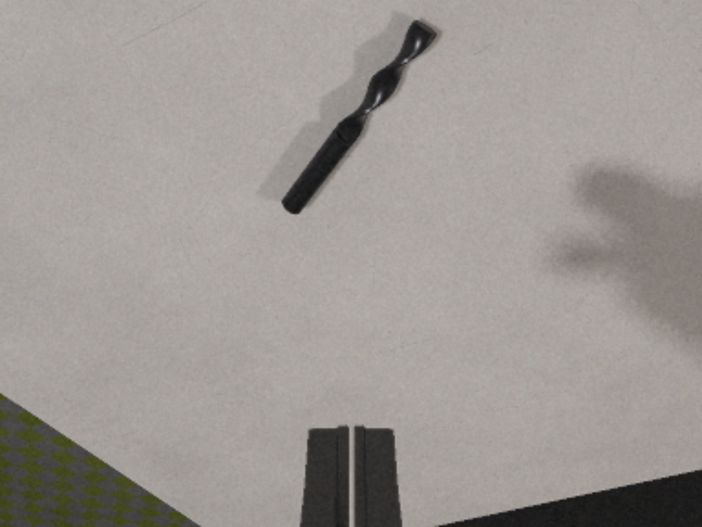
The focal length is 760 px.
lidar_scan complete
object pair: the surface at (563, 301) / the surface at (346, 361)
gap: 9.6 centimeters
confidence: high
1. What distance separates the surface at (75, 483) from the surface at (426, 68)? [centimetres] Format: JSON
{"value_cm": 213.9}
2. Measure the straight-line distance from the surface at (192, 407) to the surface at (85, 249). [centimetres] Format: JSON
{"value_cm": 10.7}
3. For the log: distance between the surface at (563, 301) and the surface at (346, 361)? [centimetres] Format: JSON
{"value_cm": 9.6}
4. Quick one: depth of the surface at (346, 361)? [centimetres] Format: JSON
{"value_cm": 33.3}
